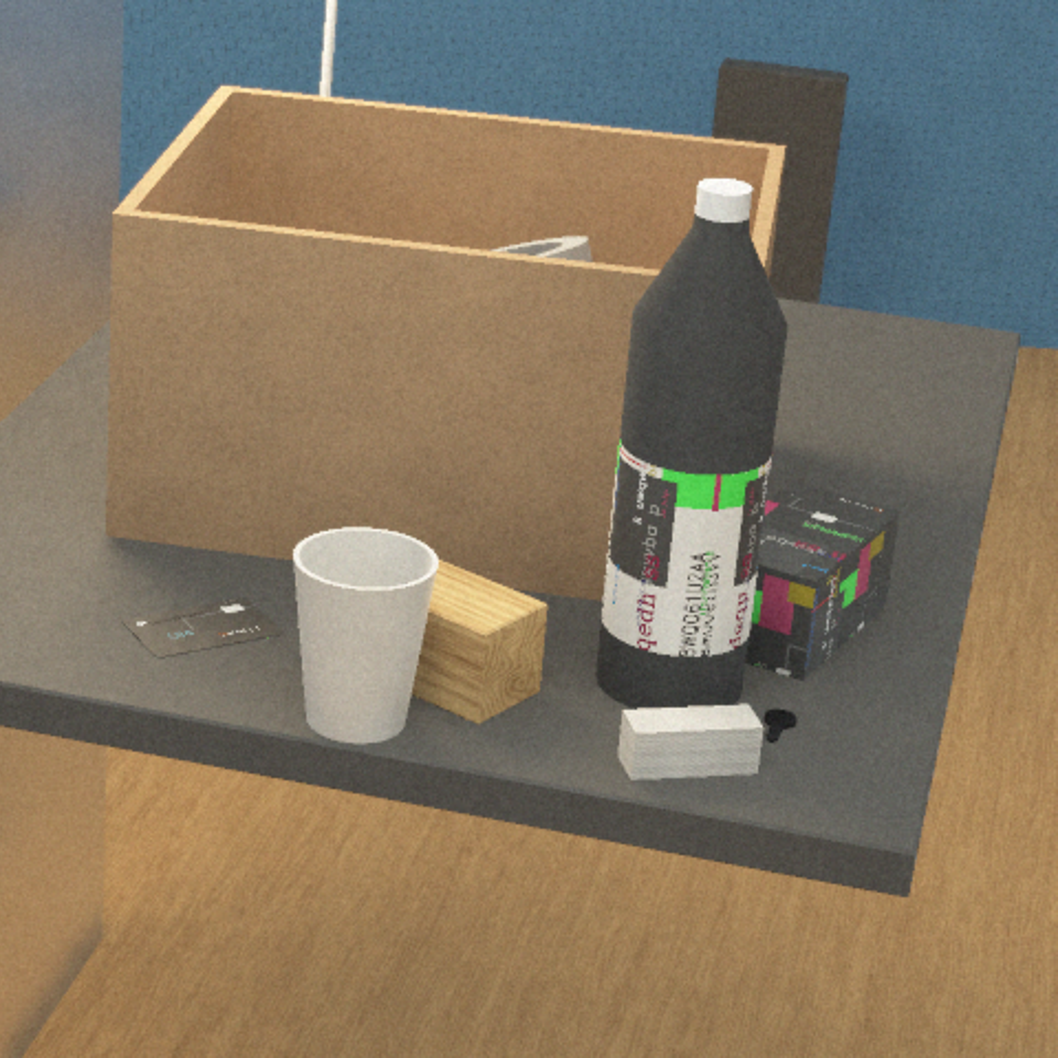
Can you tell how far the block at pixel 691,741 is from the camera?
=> 1.62 m.
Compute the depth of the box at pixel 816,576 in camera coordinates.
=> I'd say 1.72 m.
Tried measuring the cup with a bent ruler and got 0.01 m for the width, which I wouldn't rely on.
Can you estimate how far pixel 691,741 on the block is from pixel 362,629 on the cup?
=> Approximately 0.2 m.
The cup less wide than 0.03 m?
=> no
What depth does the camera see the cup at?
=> Estimated at 1.61 m.
